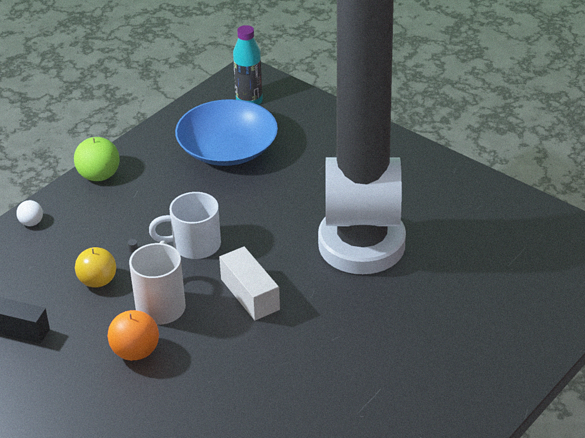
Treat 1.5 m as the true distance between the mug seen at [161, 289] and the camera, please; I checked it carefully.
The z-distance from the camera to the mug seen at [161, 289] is 1.5 m.
